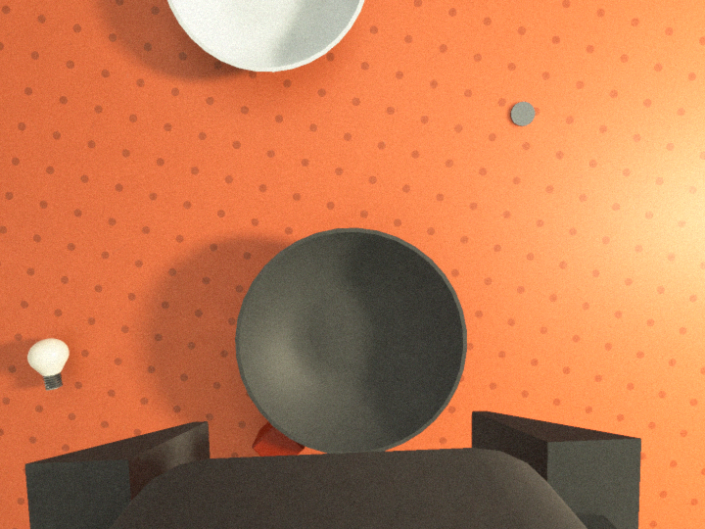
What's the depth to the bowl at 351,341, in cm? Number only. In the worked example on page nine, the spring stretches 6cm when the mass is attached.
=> 31.8
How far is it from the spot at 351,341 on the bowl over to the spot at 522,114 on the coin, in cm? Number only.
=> 23.1
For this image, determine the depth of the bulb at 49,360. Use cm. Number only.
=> 29.9
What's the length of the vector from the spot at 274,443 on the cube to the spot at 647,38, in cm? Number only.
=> 43.6
